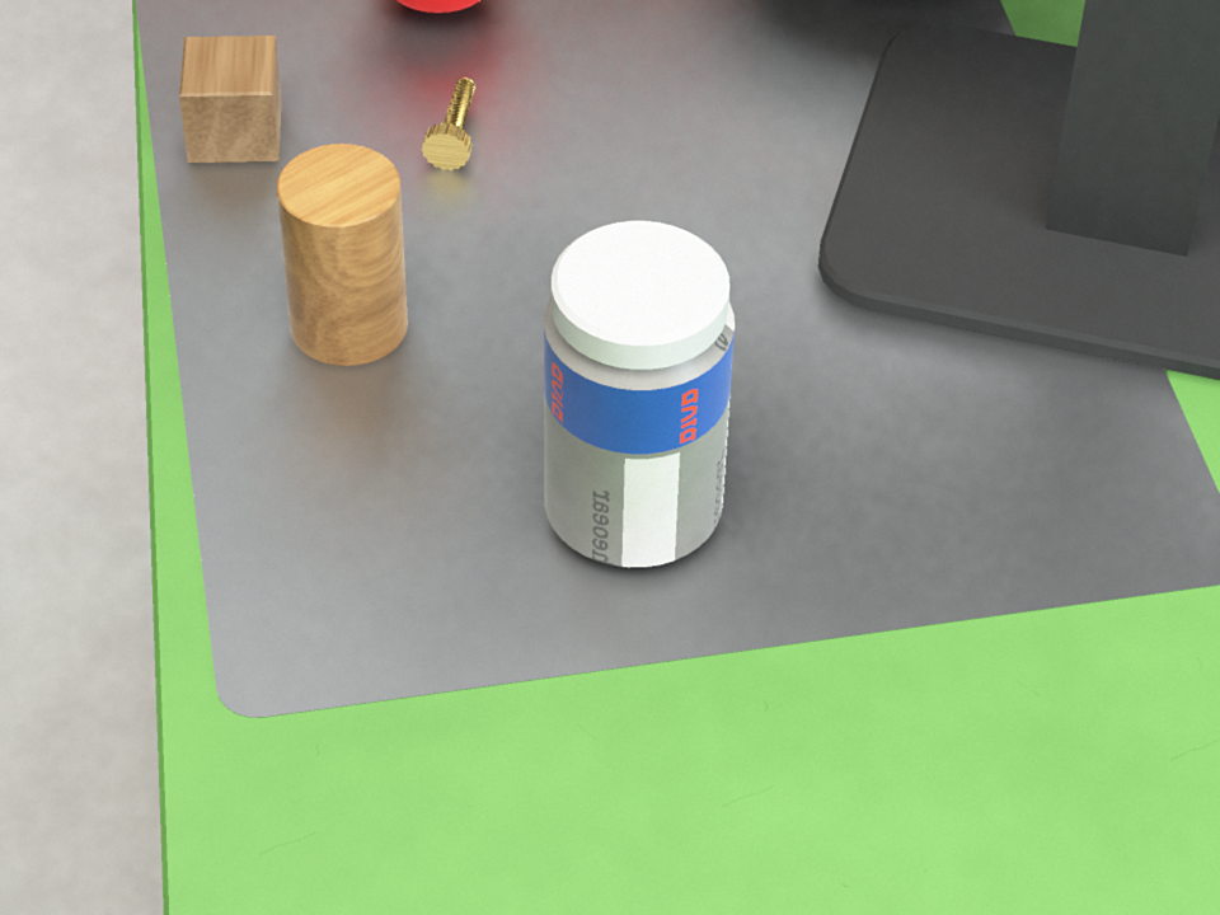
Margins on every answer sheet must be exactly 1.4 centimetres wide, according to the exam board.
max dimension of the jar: 12.2 centimetres
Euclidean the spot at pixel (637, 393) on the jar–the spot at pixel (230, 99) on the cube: 27.1 centimetres
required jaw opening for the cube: 3.9 centimetres
